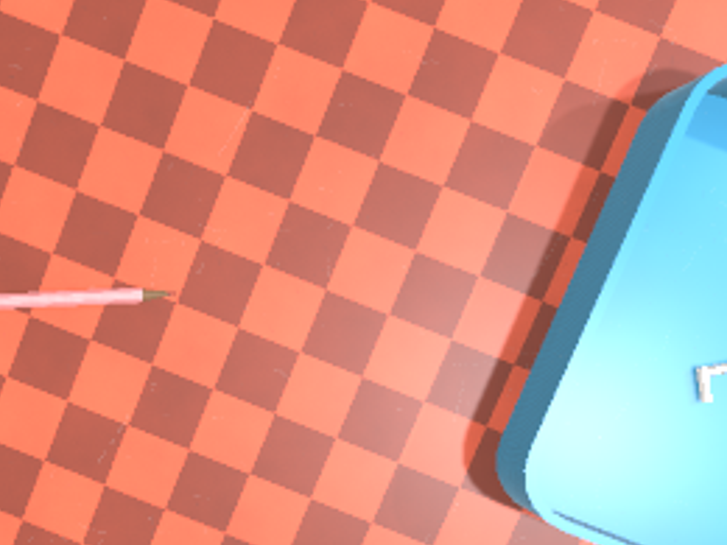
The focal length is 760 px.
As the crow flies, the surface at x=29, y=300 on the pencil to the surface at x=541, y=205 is 10.5 inches.
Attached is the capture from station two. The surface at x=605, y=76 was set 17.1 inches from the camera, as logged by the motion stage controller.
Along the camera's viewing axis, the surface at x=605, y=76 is 17.1 inches out.
